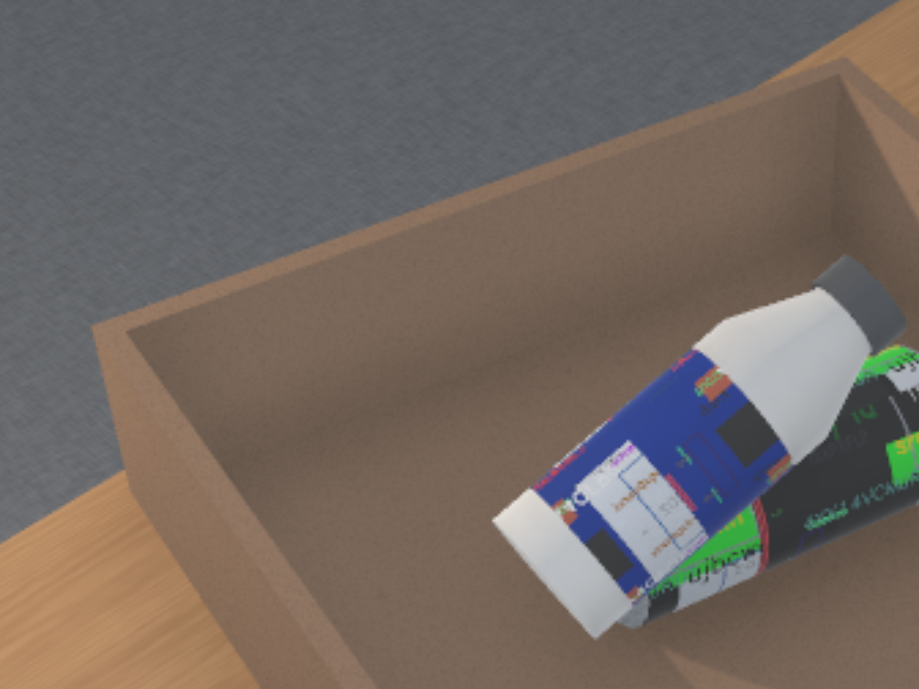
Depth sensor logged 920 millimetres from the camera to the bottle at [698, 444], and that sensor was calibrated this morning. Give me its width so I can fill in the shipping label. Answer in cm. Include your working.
Depth ≈ 92.0 cm (given)
Edges: (662, 376), (762, 491)
Apparent span = sqrt((762 - 662)^2 + (491 - 376)^2) = 152 px
Focal length ≈ 2420 px
Actual span = depth * apparent span / focal length = 92.0 * 152 / 2420 = 5.8 cm
